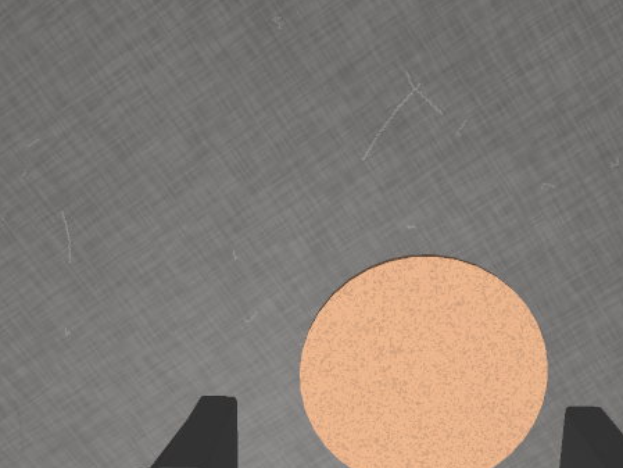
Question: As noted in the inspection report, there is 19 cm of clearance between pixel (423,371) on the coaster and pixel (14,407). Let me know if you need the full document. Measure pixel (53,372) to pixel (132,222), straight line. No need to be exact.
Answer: 8 cm.

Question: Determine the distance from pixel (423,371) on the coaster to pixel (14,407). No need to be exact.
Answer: 19 cm.

